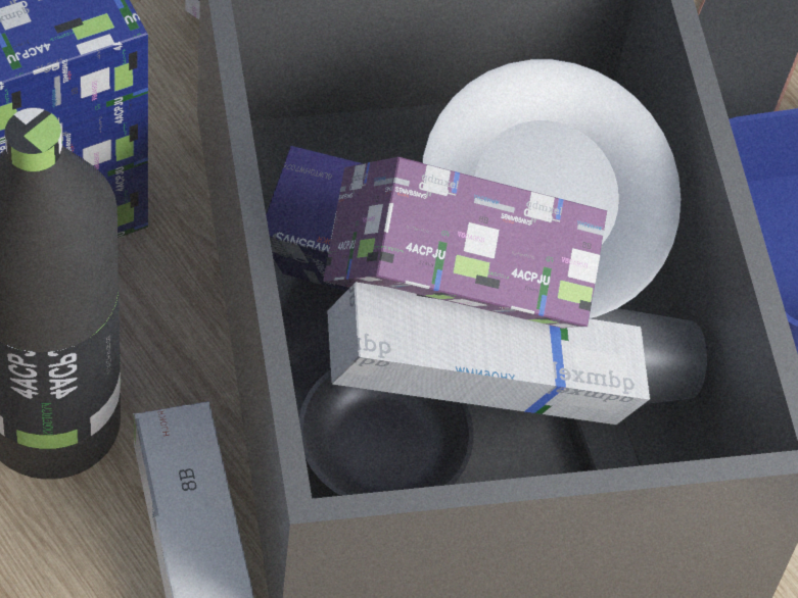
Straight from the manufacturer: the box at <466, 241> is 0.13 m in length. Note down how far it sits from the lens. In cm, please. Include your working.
Actual span = 13.0 cm (your figure)
Endpoints: (335, 214), (598, 264)
Span in pixels = √((598 − 335)² + (264 − 214)²) = 268 px
Focal length ≈ 2570 px
Depth = focal length × actual span ÷ span in pixels = 2570 × 13.0 ÷ 268 = 124.7 cm
